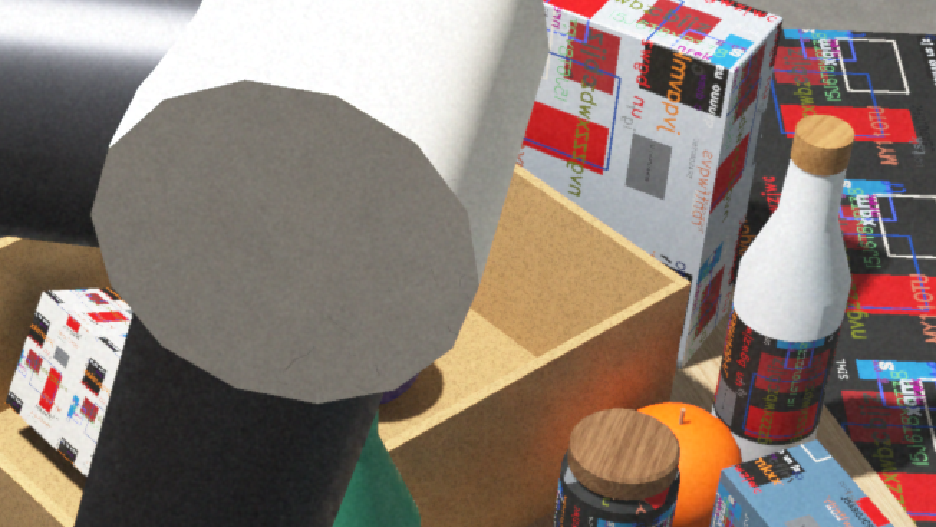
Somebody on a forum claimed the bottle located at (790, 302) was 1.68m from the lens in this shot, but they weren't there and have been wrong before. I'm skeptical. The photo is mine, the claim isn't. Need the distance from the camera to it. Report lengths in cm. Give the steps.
Actual size ≈ 5.8 cm
Edges: (737, 278), (845, 300)
Size in pixels = √((845 − 737)² + (300 − 278)²) = 110 px
Focal length ≈ 2520 px
Depth = focal length × actual size ÷ size in pixels = 2520 × 5.8 ÷ 110 = 132.9 cm
